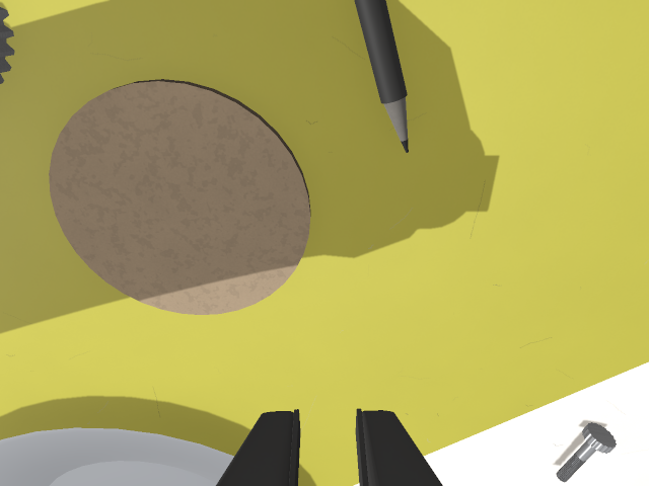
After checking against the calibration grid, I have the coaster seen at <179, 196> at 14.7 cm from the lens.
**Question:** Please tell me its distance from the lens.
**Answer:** 14.7 cm

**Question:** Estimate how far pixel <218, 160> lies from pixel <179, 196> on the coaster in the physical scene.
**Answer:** around 2 cm

